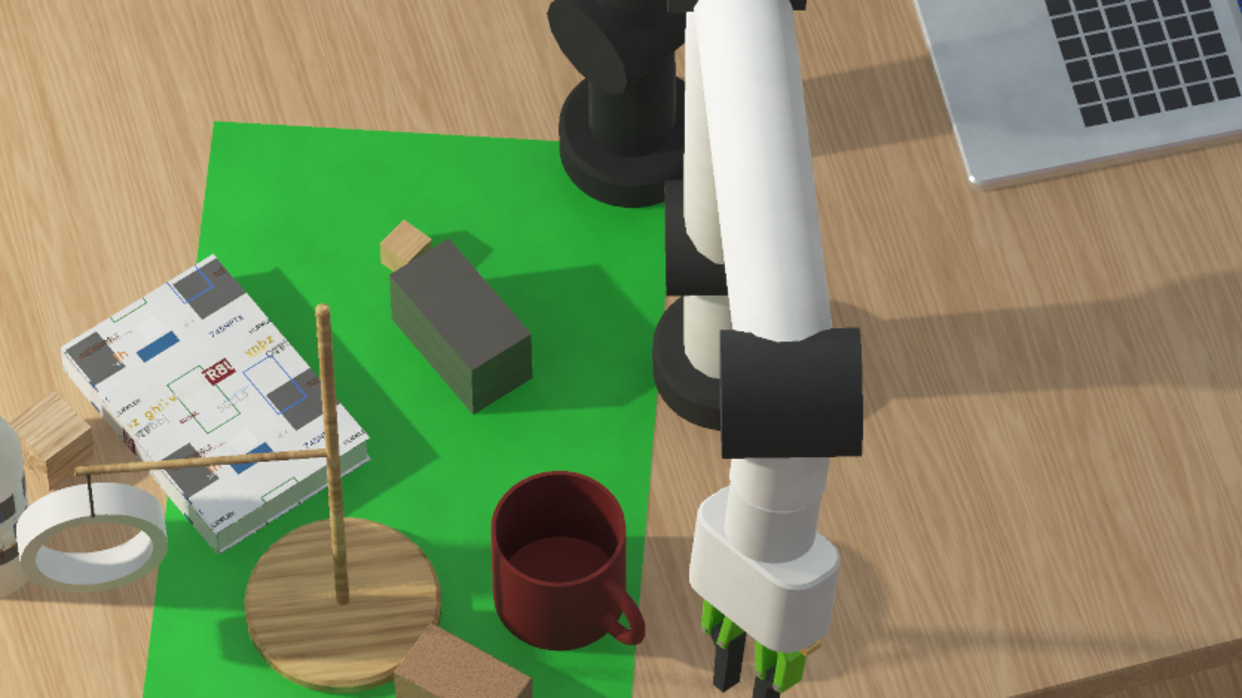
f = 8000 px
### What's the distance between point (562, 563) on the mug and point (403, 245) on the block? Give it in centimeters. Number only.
26

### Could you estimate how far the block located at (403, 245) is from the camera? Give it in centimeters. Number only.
541

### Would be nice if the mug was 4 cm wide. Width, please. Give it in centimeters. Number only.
9

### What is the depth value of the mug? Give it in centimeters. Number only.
529

